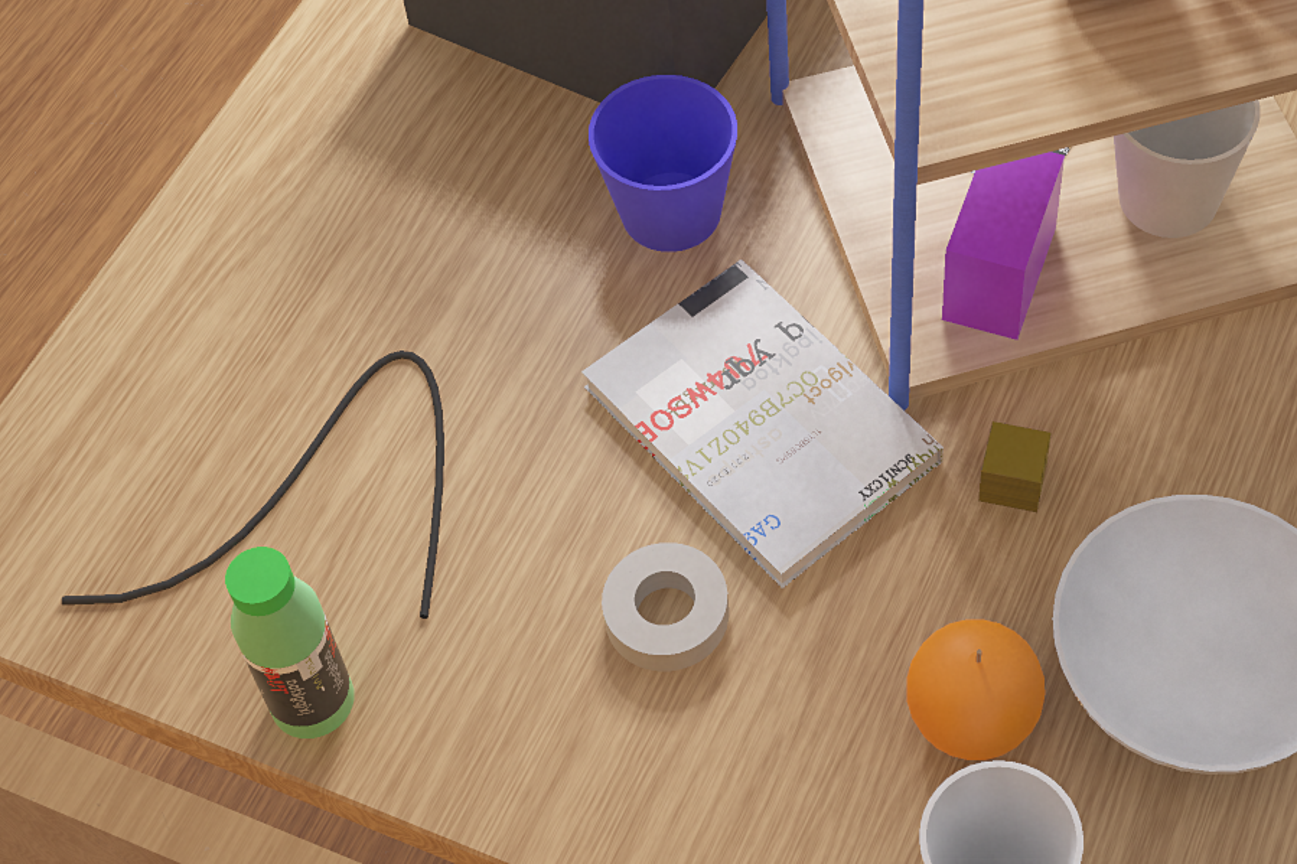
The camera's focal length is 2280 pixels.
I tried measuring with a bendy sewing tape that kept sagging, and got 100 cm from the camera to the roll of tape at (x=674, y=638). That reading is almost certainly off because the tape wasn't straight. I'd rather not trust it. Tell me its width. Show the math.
Distance from the camera ≈ 119.4 cm
Opposite edges: (602, 606), (727, 606)
Apparent size = 727 - 602 = 125 px
Physical size = distance from the camera × apparent size / focal length = 119.4 × 125 / 2280 = 6.5 cm
